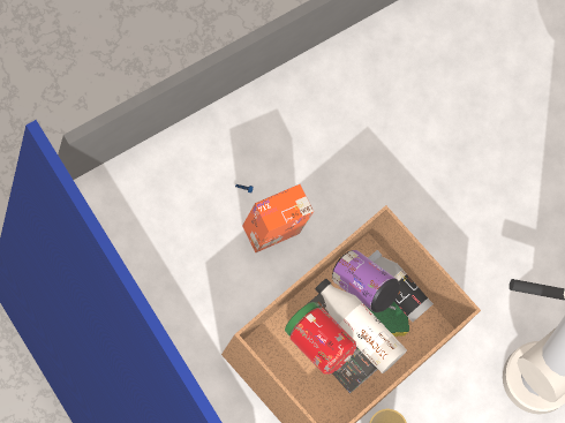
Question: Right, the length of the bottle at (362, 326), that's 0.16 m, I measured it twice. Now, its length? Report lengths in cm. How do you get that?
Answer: Real span = 16.0 cm (from the question)
So the length is 16.0 cm.
